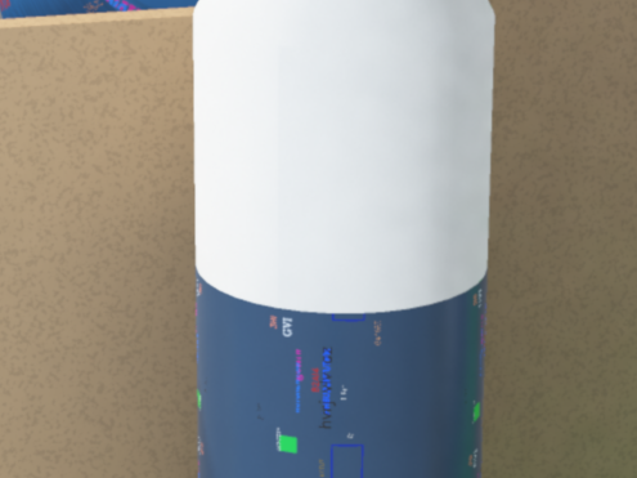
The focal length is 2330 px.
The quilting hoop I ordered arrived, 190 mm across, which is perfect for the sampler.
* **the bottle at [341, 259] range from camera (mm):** 661
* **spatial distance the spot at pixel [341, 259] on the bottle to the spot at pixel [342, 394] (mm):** 41
